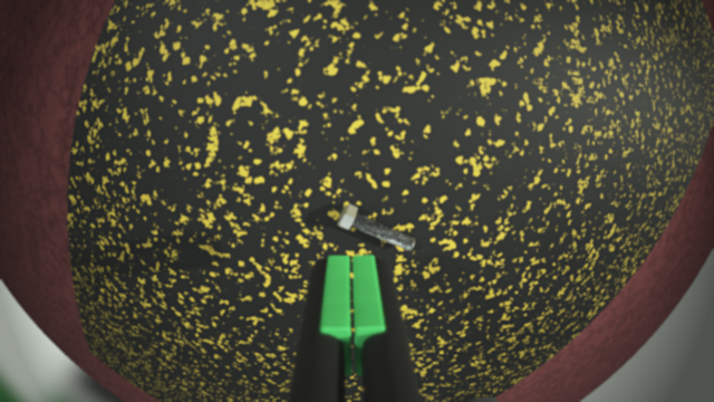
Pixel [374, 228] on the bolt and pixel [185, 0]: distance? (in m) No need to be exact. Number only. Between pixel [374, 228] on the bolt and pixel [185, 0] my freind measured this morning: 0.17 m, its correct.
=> 0.17
